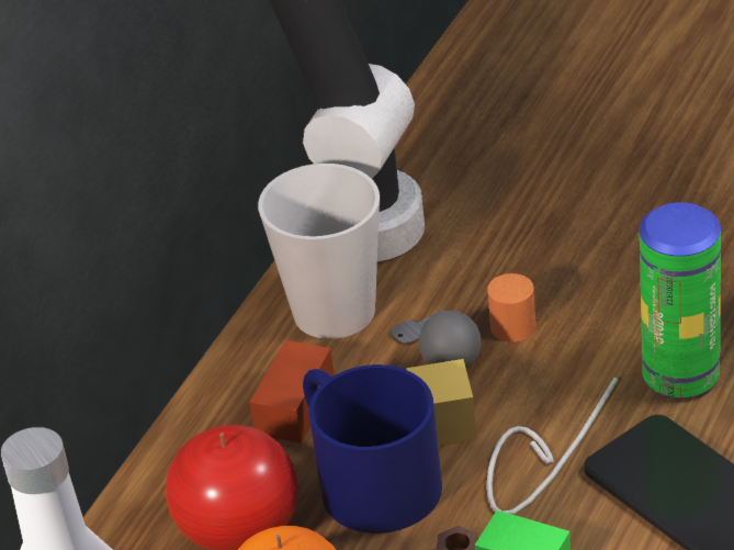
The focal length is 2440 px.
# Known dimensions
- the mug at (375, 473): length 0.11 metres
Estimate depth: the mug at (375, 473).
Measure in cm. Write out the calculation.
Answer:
True span: about 11.0 cm (from the question)
Opposite edges: (365, 366), (382, 533)
Span in the image = sqrt((382 - 365)^2 + (533 - 366)^2) = 168 px
Depth = focal length * true span / span in the image = 2440 * 11.0 / 168 = 159.8 cm
